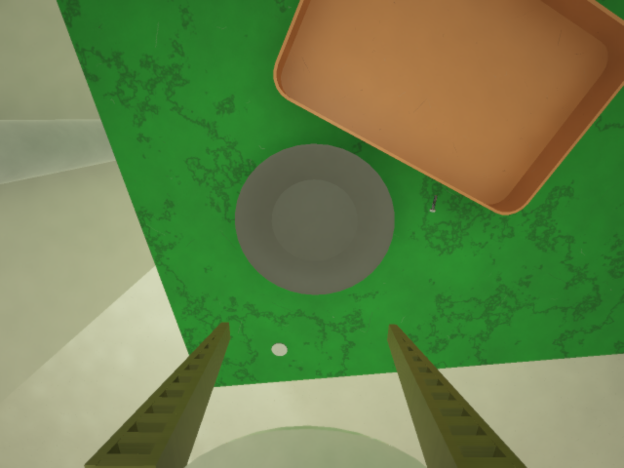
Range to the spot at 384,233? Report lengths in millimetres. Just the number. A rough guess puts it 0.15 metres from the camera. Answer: 295
